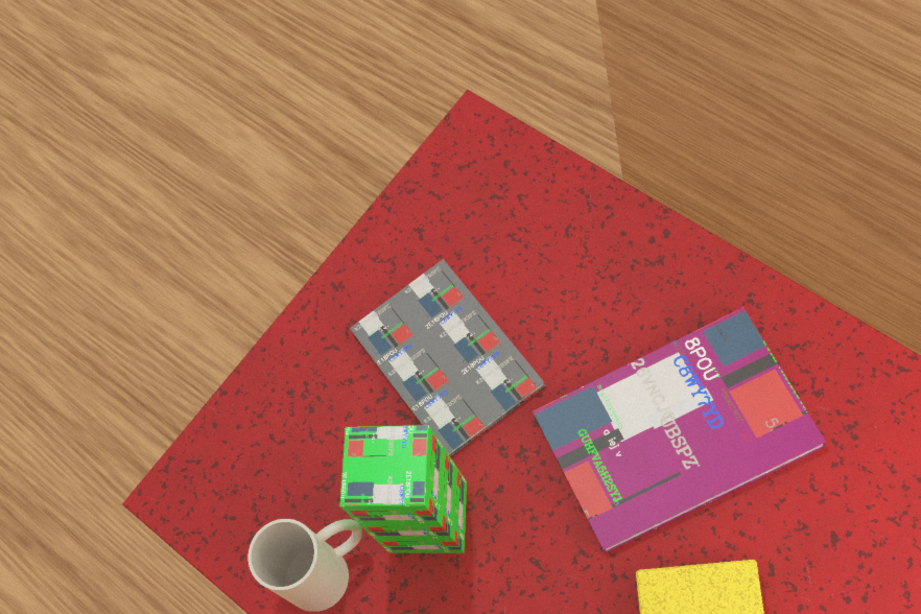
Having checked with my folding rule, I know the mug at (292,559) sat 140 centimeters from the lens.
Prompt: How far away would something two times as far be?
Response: 280 centimeters

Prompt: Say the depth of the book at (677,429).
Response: Roughly 133.4 centimeters

